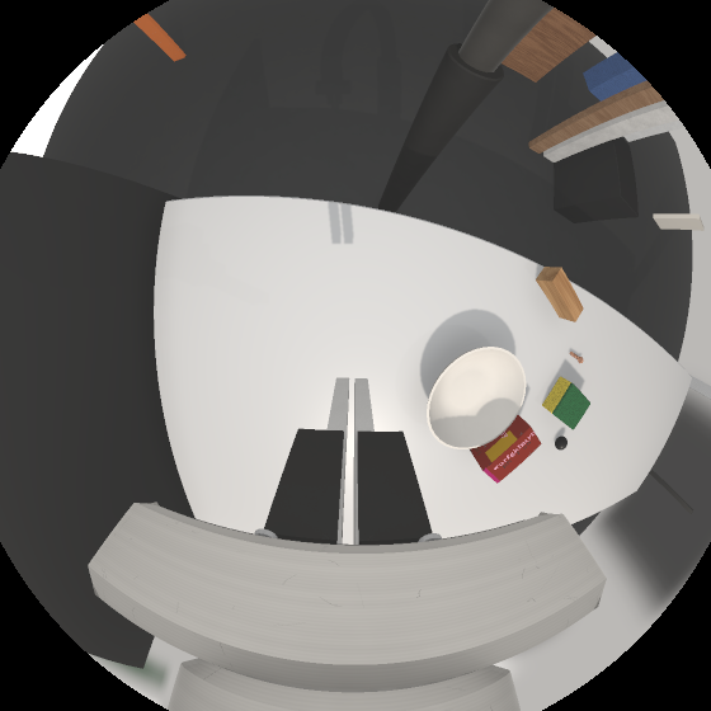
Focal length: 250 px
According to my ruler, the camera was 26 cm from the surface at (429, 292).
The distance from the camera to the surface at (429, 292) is 26 cm.
